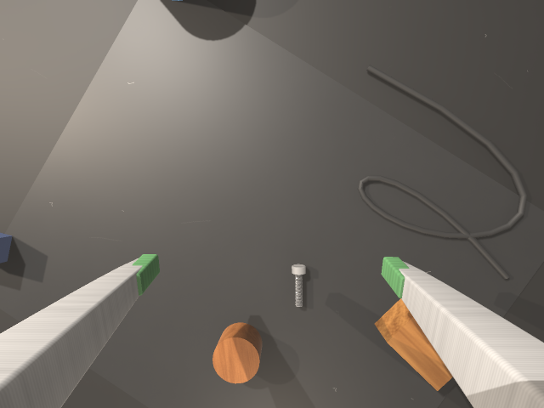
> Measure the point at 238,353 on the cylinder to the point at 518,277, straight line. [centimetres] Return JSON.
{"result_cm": 19.4}
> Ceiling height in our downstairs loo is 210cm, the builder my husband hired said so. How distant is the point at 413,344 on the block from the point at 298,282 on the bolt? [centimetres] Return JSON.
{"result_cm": 7.8}
